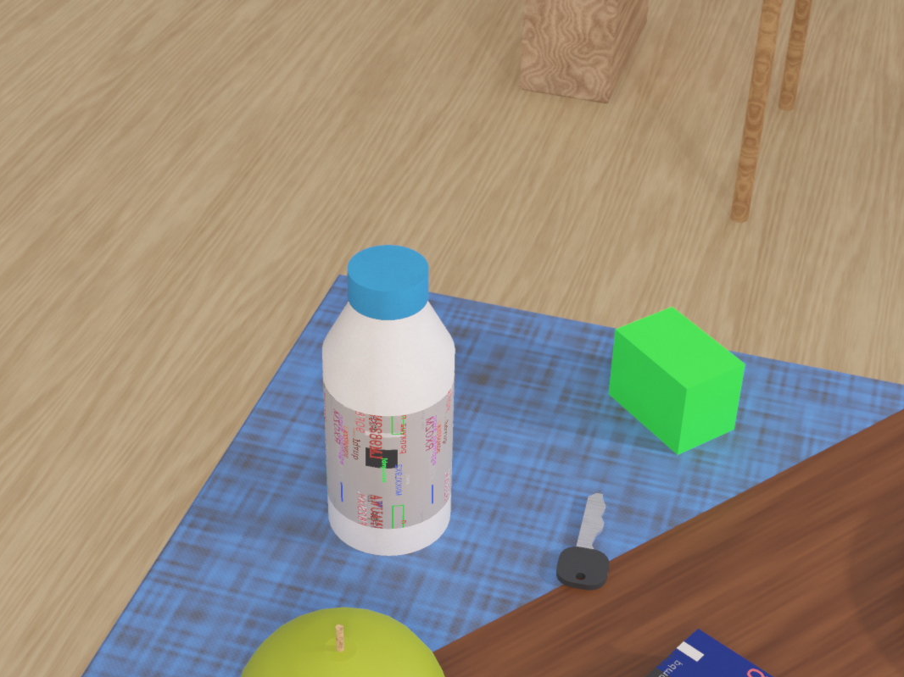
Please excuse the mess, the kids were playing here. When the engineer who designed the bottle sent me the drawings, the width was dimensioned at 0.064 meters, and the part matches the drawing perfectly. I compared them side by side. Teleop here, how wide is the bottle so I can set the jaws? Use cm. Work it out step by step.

Real size ≈ 6.4 cm, as given
There's nothing to calculate: the width is 6.4 cm.
